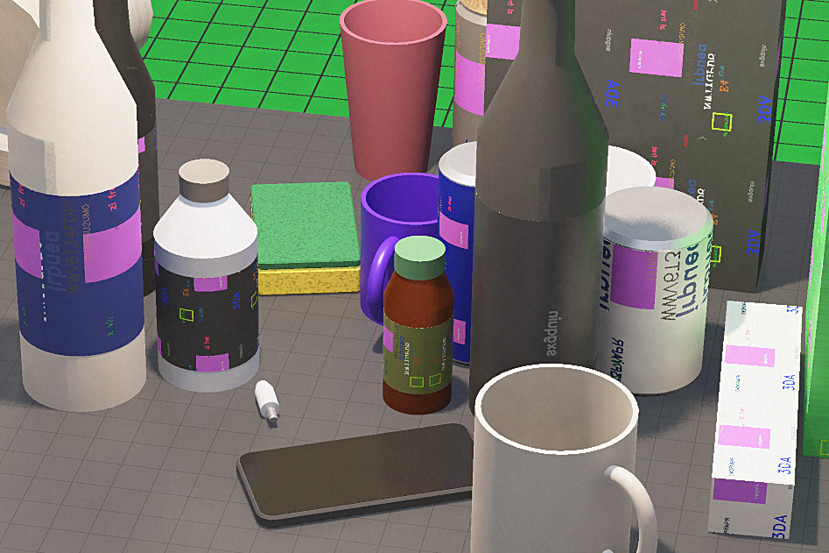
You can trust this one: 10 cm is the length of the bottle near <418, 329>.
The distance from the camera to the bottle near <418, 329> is 159 cm.
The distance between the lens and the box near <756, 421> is 155 cm.
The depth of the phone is 156 cm.
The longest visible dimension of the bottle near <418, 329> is 10 cm.
